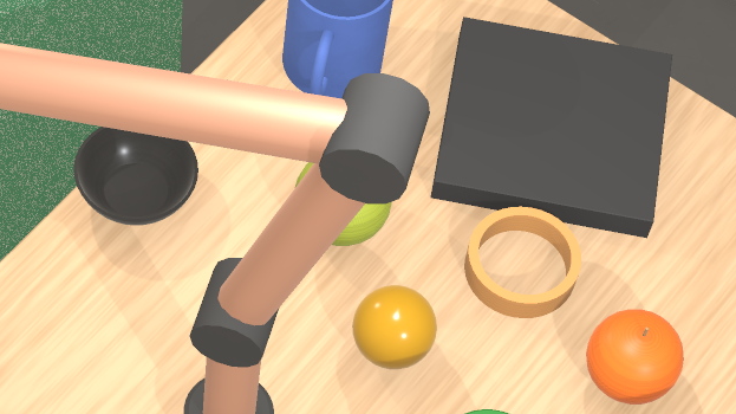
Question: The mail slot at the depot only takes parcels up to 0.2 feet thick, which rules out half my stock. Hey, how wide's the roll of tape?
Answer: ~0.3 feet

